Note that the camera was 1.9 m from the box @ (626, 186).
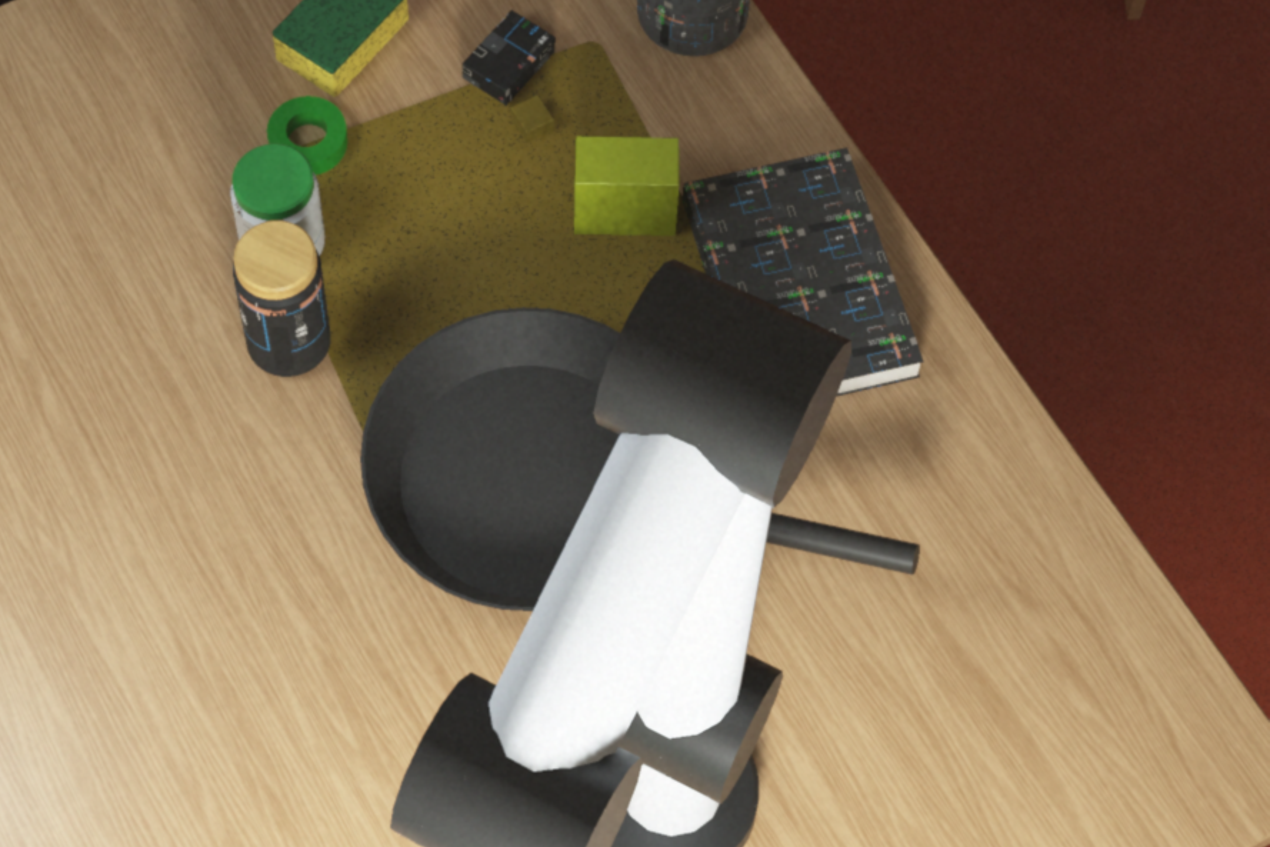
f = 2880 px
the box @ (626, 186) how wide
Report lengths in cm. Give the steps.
Depth = 190.0 cm (given)
Endpoints: (576, 185), (678, 186)
Span in pixels = √((678 − 576)² + (186 − 185)²) = 102 px
Physical span = depth × span in pixels / focal length = 190.0 × 102 / 2880 = 6.7 cm
